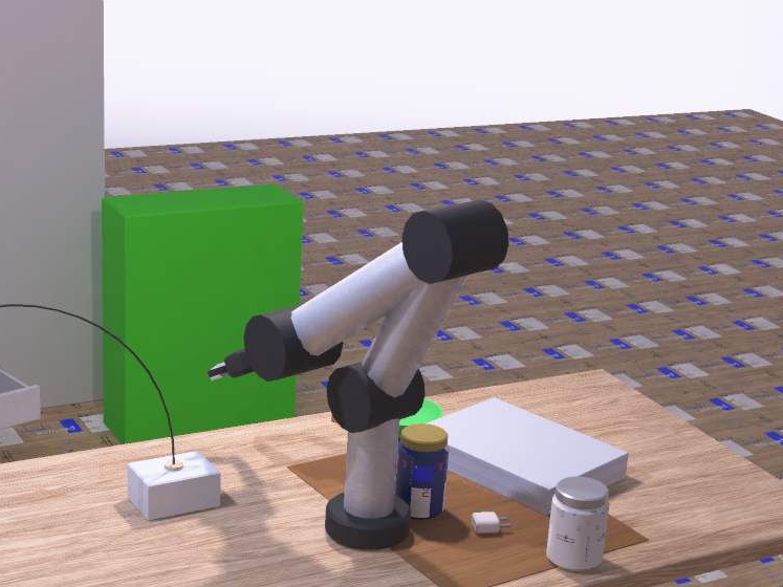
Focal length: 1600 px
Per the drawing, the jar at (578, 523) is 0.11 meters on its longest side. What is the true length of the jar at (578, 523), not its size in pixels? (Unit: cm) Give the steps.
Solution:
Physical size = 11.0 cm, as given
Answer: 11.0 cm
